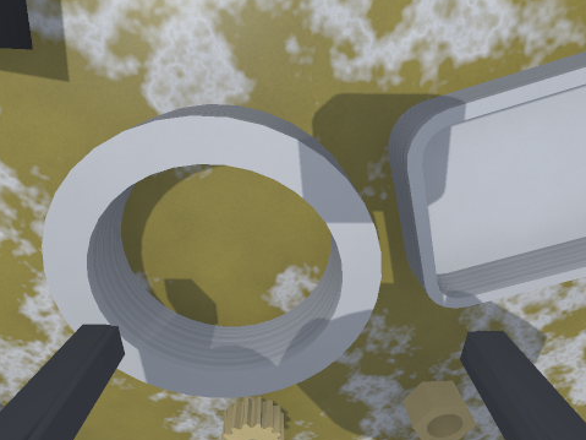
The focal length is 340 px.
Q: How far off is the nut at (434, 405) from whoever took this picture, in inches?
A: 5.8 inches
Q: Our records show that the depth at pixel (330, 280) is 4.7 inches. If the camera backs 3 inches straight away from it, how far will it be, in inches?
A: 7.7 inches
